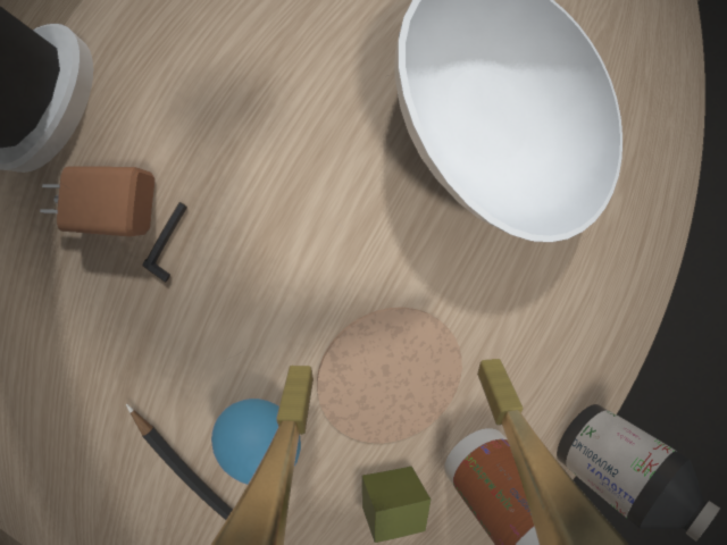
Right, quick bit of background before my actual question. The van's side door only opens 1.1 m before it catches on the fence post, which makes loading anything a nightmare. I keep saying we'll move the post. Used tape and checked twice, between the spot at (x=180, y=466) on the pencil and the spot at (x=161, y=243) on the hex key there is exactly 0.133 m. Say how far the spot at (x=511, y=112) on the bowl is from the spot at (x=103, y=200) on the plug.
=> Around 0.225 m
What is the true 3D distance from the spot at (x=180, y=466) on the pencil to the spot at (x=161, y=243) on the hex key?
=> 0.133 m
